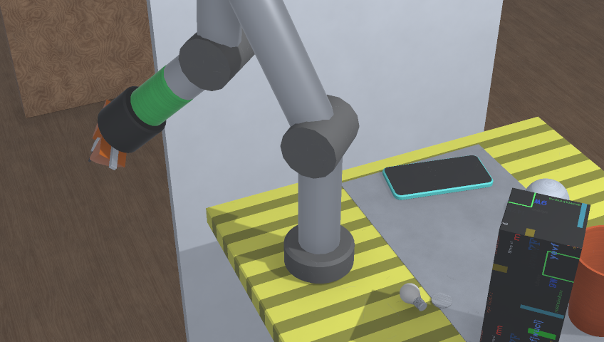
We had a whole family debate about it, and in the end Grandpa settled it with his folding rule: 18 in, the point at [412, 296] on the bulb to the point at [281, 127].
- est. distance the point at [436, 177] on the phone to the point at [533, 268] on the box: 16 in.
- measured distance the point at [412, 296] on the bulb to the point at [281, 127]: 18 in.
